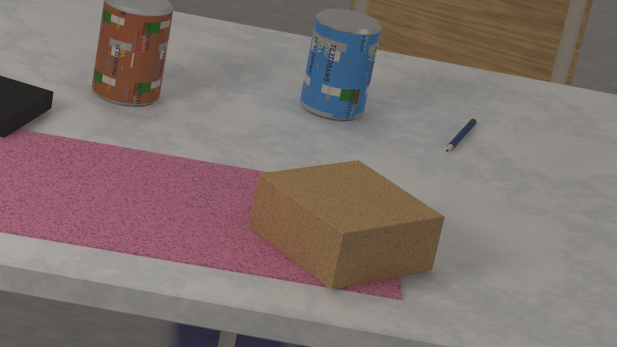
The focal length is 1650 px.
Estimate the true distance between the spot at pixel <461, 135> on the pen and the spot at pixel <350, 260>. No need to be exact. 44 centimeters
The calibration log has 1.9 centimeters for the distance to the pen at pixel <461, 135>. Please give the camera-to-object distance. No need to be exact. It looks closer to 185 centimeters, so I'd double-check that 1.9 centimeters.
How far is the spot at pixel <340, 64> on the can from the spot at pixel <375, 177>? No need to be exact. 28 centimeters
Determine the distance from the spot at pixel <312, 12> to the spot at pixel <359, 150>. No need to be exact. 336 centimeters
